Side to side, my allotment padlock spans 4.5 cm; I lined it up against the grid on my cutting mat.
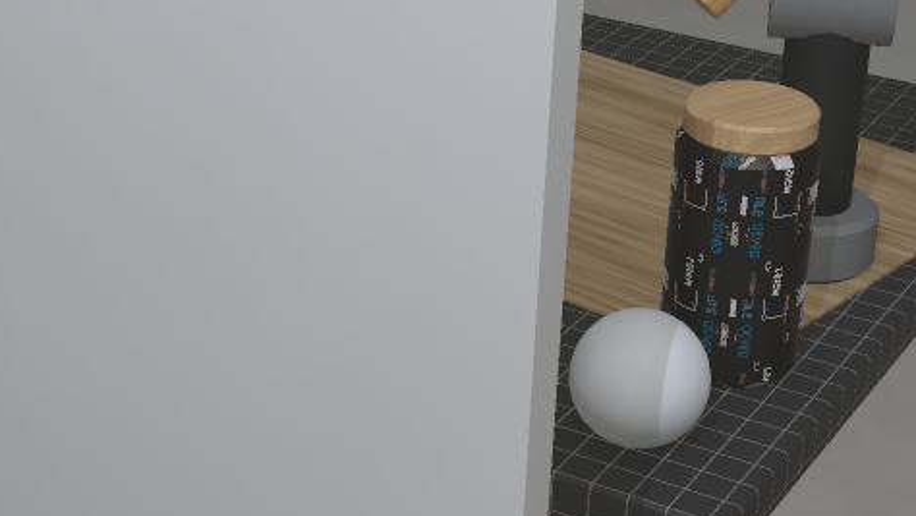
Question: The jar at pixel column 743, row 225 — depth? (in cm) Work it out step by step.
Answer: Physical size ≈ 6.9 cm
Edge pixels: (668, 227), (810, 241)
Apparent size = √((810 - 668)² + (241 - 227)²) = 143 px
Focal length ≈ 2240 px
Distance from the camera = focal length · physical size / apparent size = 2240 · 6.9 / 143 = 108.1 cm
